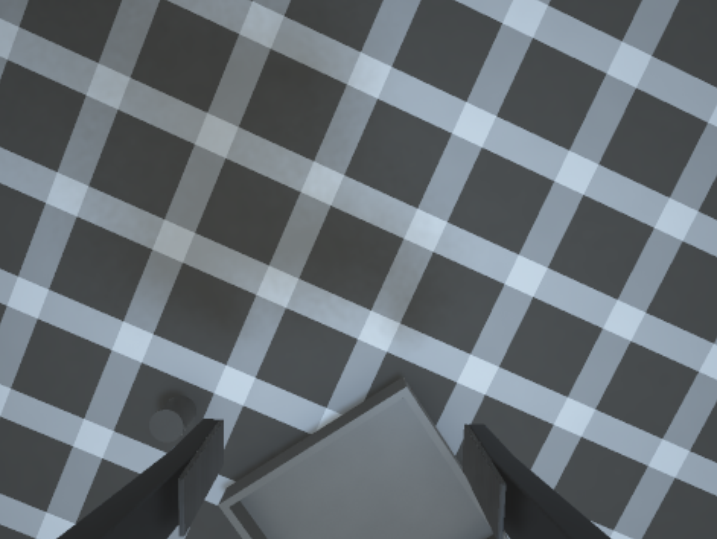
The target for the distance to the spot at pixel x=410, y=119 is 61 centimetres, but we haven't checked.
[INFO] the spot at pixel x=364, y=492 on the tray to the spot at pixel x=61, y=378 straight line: 17.1 centimetres.
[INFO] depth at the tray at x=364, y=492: 21 centimetres.
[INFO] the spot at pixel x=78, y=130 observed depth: 19.2 centimetres.
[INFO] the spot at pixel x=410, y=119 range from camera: 19.5 centimetres.
